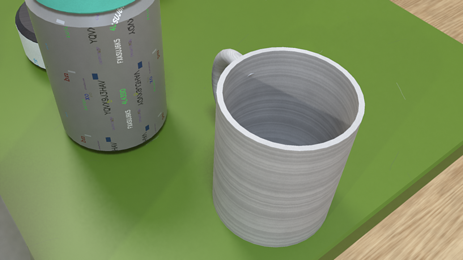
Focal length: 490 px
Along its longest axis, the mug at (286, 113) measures 118 mm.
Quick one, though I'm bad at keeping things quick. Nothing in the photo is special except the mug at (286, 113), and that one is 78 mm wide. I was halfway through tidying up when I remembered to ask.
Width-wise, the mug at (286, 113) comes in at 78 mm.
